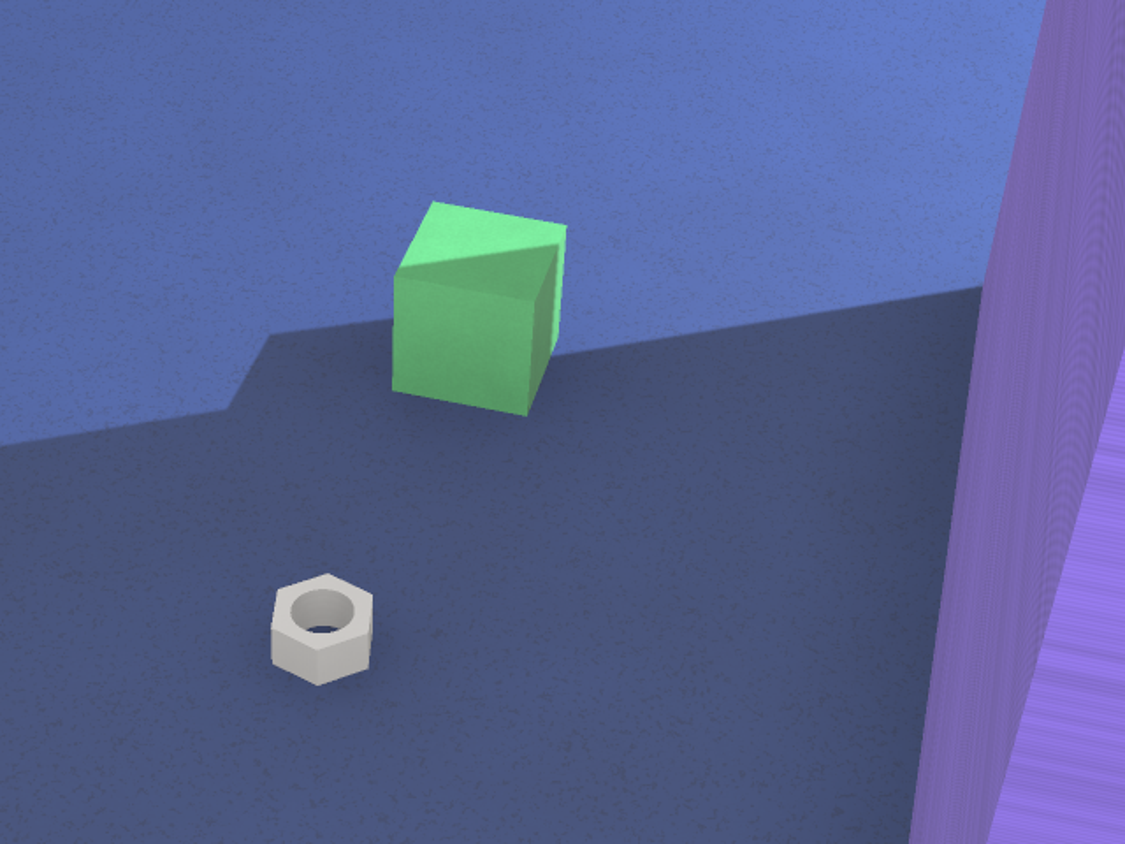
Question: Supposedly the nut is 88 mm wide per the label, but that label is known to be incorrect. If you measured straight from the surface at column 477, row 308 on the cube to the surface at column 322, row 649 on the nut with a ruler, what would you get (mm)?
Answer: It's about 98 mm.

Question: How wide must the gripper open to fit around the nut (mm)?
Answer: Just about 20 mm.

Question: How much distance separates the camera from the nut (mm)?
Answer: Approximately 425 mm.

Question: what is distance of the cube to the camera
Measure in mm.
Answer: Roughly 487 mm.

